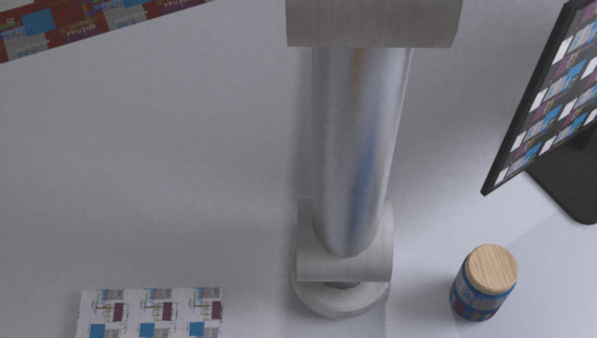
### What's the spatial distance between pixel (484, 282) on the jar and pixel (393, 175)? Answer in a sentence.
Taking depth into account, pixel (484, 282) on the jar and pixel (393, 175) are 243 millimetres apart.

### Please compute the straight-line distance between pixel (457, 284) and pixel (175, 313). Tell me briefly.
The straight-line distance between pixel (457, 284) and pixel (175, 313) is 349 millimetres.

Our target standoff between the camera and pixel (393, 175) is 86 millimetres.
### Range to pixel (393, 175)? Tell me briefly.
The z-distance from the camera to pixel (393, 175) is 983 millimetres.

